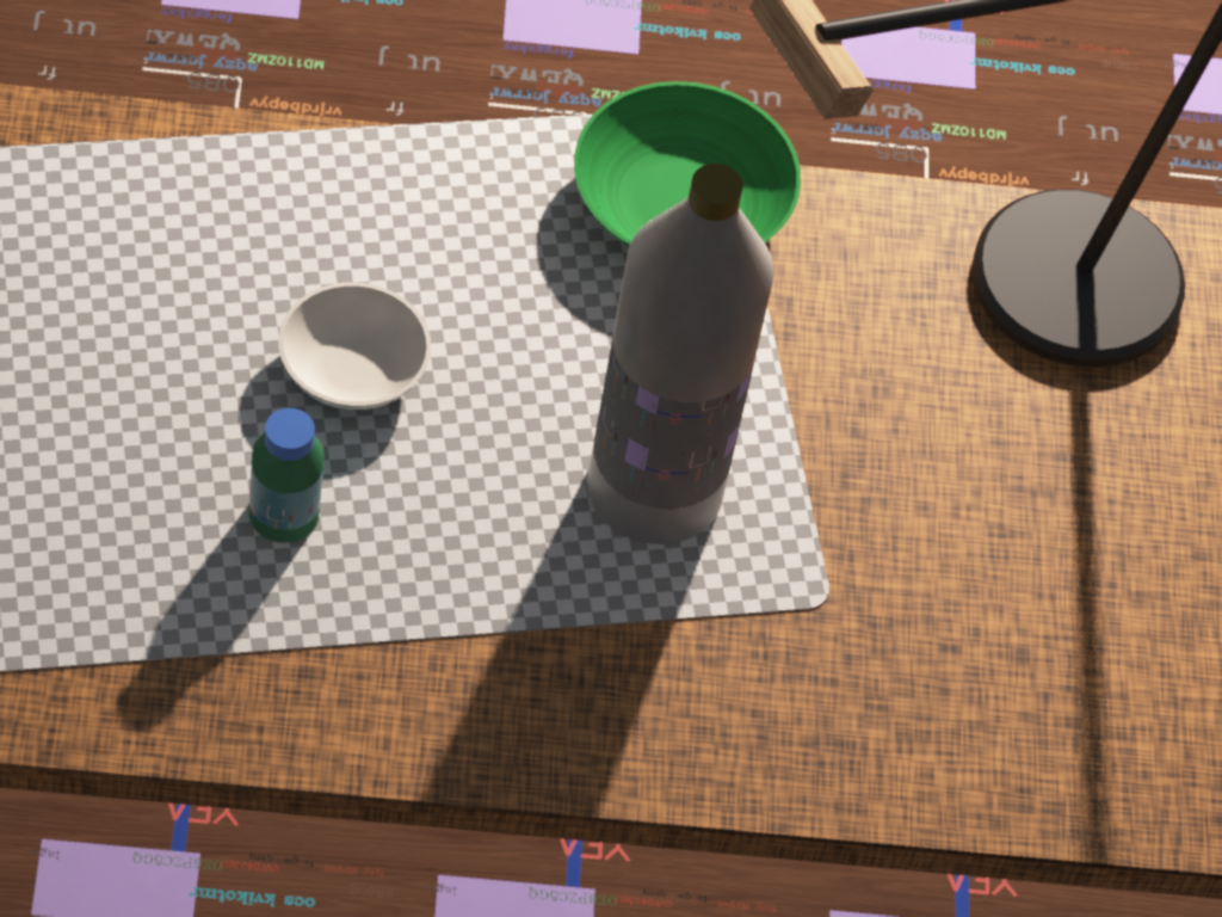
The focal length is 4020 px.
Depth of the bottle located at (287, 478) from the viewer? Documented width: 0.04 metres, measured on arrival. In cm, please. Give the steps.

True span ≈ 4.0 cm (your figure)
Endpoints: (251, 473), (321, 478)
Apparent span = √((321 - 251)² + (478 - 473)²) = 70 px
Depth = focal length × true span / apparent span = 4020 × 4.0 / 70 = 229.7 cm
